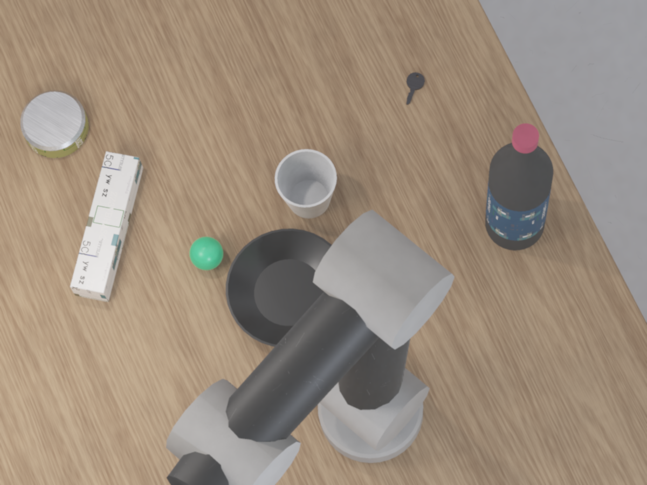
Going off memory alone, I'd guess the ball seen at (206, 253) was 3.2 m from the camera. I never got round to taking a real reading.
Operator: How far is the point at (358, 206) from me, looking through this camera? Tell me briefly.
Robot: I'd estimate 2.54 m.
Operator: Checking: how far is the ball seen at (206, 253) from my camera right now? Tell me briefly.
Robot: About 2.49 m from the camera.
